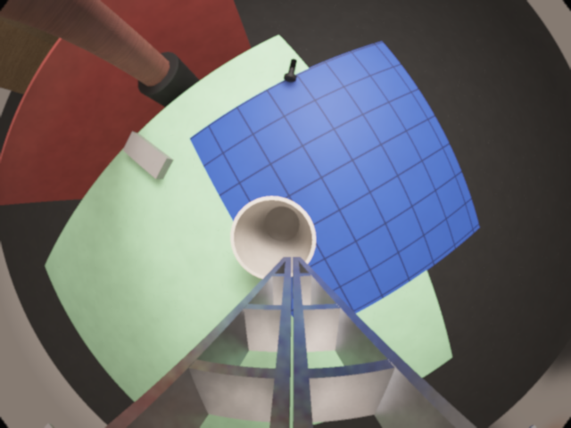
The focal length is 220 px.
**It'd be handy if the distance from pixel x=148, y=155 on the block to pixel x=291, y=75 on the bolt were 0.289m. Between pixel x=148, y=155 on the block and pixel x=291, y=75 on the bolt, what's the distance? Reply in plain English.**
Straight line: 0.245m.

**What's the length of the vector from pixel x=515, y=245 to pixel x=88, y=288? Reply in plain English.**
roughly 2.03m

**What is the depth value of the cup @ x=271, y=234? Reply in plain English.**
Roughly 0.299m.

